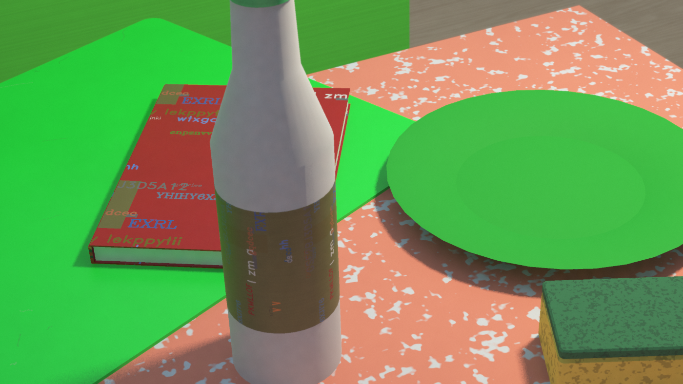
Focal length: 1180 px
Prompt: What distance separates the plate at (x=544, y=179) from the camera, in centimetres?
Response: approx. 77.3 centimeters

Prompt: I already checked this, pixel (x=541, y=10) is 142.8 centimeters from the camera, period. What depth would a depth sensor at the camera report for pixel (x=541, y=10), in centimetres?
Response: 142.8 centimeters

